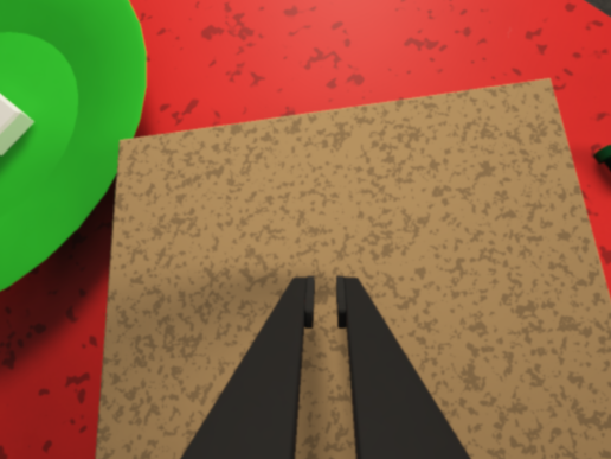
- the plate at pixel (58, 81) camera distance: 23 centimetres
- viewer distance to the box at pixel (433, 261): 14 centimetres
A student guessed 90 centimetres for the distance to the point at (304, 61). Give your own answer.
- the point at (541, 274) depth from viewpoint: 14 centimetres
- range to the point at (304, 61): 22 centimetres
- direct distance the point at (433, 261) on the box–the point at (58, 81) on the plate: 20 centimetres
